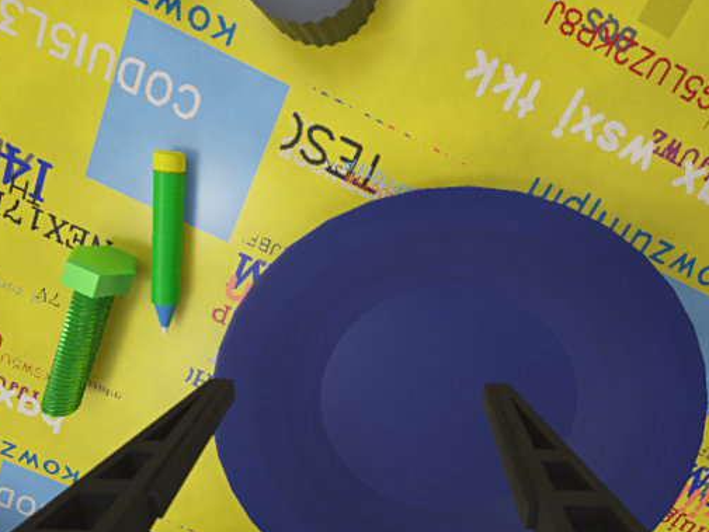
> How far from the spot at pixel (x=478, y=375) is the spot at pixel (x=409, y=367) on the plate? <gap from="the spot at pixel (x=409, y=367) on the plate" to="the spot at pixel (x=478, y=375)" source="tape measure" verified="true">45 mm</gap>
45 mm
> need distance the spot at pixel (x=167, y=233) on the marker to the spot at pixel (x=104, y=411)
152 mm
